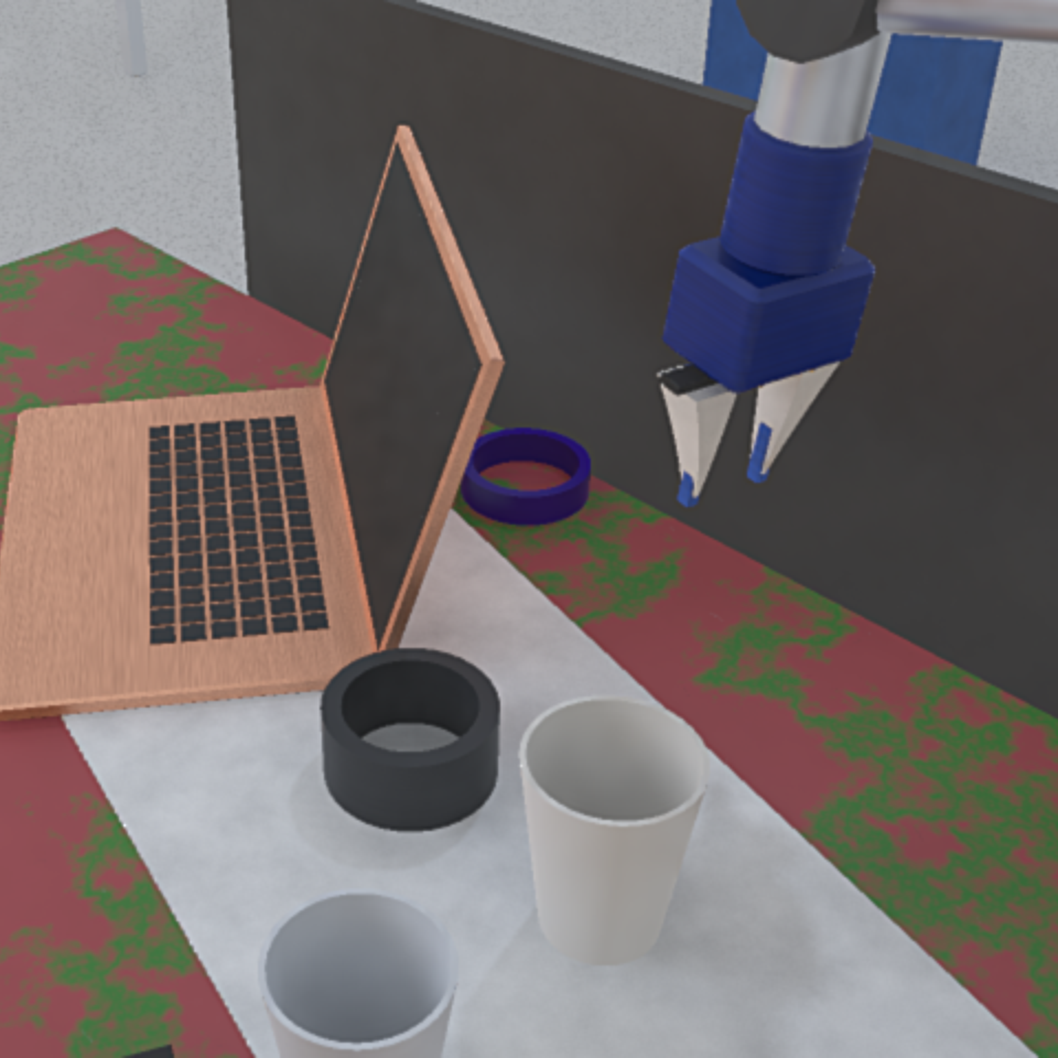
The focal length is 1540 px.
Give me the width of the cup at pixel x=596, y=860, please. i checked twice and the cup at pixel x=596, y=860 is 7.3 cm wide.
7.3 cm
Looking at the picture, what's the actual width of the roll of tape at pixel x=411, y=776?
roughly 9.3 cm
